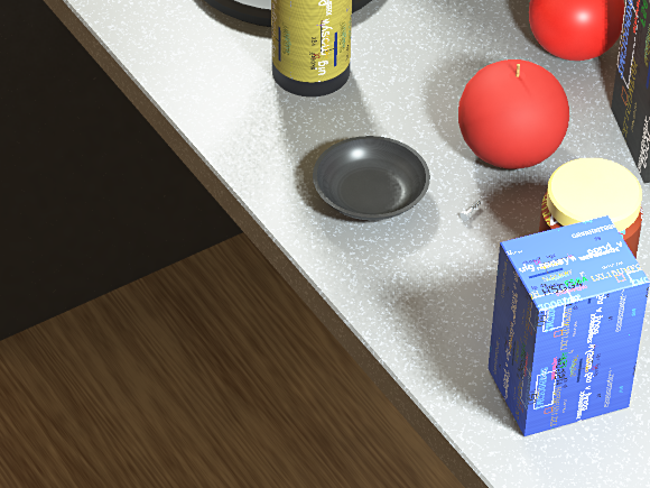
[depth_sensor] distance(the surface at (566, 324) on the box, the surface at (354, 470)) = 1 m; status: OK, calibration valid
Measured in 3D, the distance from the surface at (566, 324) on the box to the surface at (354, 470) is 1 m.
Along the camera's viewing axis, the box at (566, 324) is 1.4 m out.
